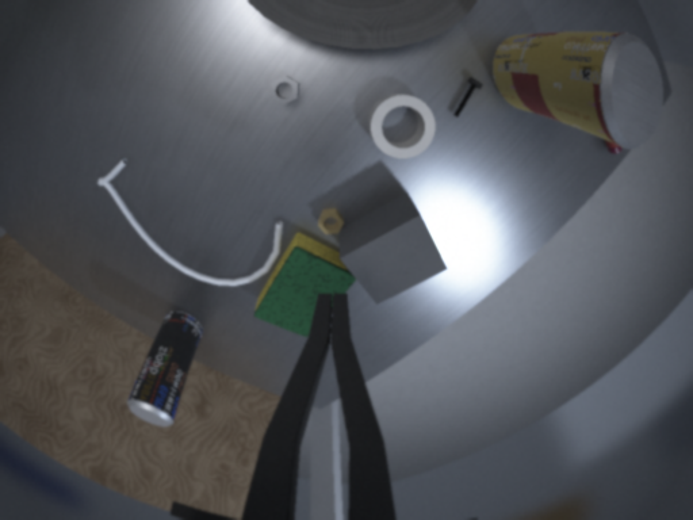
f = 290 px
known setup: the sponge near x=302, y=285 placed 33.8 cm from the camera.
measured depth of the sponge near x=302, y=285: 33.8 cm
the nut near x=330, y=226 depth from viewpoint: 33.2 cm
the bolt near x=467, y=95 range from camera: 24.2 cm
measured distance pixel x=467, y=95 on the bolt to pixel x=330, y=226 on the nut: 21.1 cm
